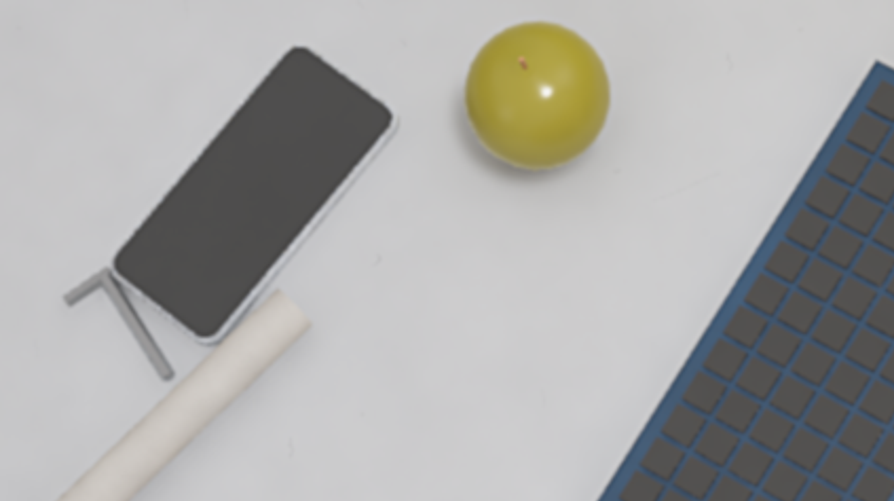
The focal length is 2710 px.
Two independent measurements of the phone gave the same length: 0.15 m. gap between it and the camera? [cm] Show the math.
Physical size = 15.0 cm (from the question)
Edges: (157, 310), (352, 76)
Size in the image = sqrt((352 - 157)**2 + (310 - 76)**2) = 305 px
Distance from the camera = focal length * physical size / size in the image = 2710 * 15.0 / 305 = 133.3 cm
